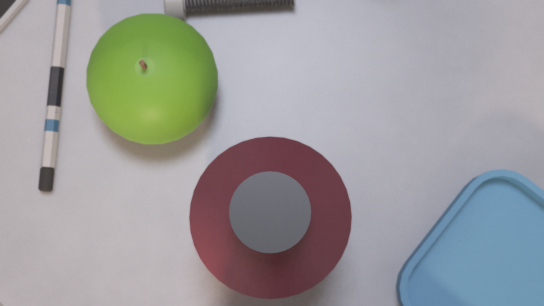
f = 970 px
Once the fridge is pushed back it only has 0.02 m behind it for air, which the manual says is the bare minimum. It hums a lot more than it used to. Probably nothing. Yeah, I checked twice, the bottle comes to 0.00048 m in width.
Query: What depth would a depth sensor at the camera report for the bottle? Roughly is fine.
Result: 0.36 m
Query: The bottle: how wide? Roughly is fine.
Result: 0.00048 m can't be right. It looks like about 0.07 m.
